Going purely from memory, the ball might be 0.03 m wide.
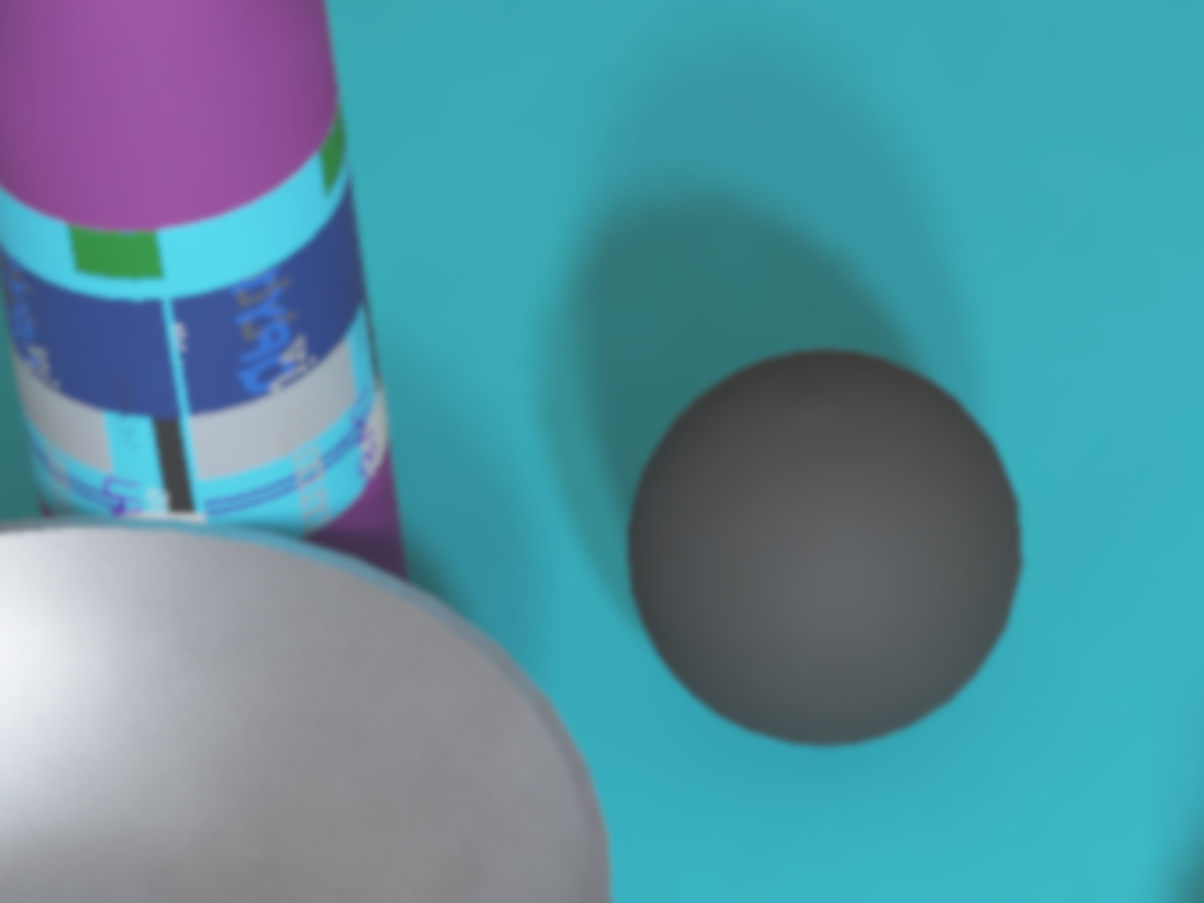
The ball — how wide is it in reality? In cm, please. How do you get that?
Depth ≈ 139.1 cm
Edge pixels: (685, 688), (964, 408)
Size in the image = sqrt((964 - 685)^2 + (688 - 408)^2) = 395 px
Focal length ≈ 8350 px
Actual size = depth * size in the image / focal length = 139.1 * 395 / 8350 = 6.6 cm
